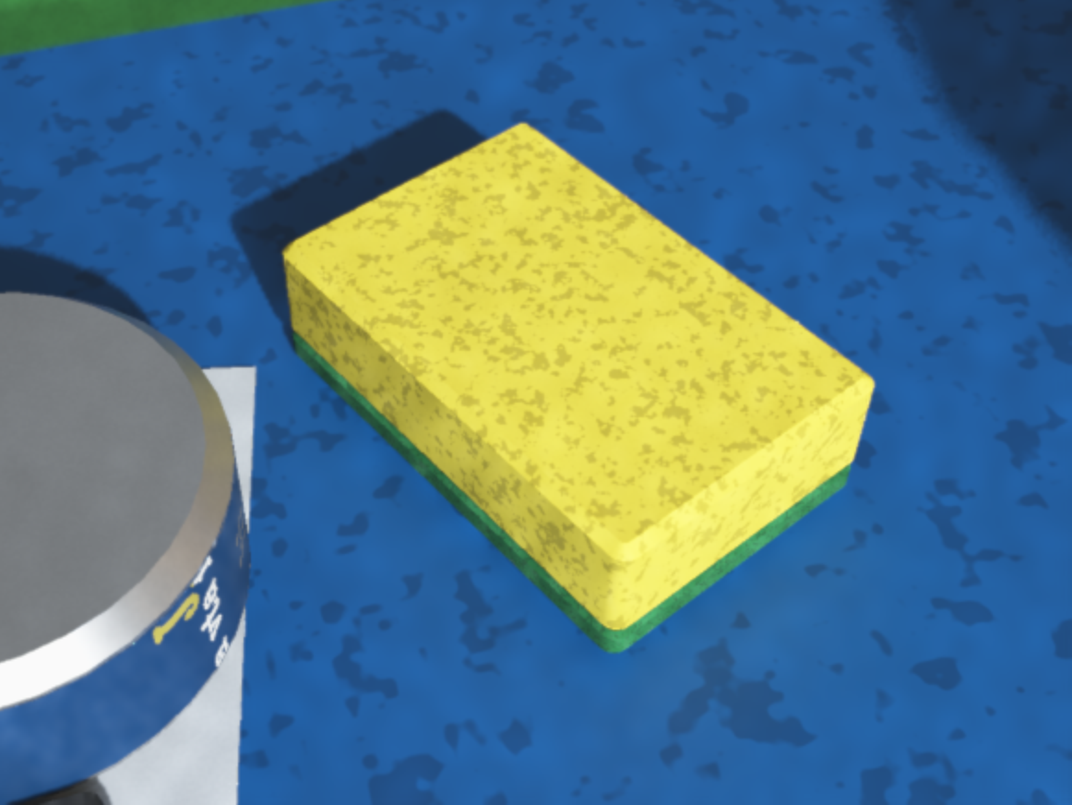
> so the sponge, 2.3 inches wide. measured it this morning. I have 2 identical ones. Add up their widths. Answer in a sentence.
That would be 4.6 inches.
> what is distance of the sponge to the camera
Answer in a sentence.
In camera coordinates, the sponge has a depth of 9.4 inches.
